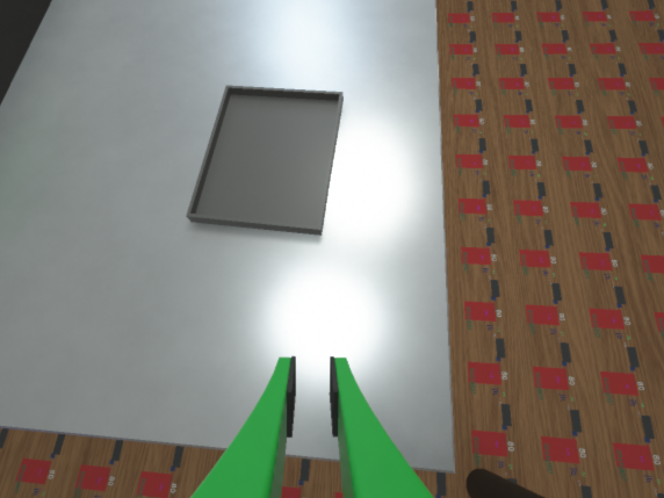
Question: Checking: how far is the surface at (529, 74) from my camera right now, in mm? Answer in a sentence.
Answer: The range from the camera to the surface at (529, 74) is 1619 millimetres.

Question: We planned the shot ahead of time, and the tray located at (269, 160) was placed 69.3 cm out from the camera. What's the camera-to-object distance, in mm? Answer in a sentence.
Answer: The depth at the tray located at (269, 160) is 693 millimetres.

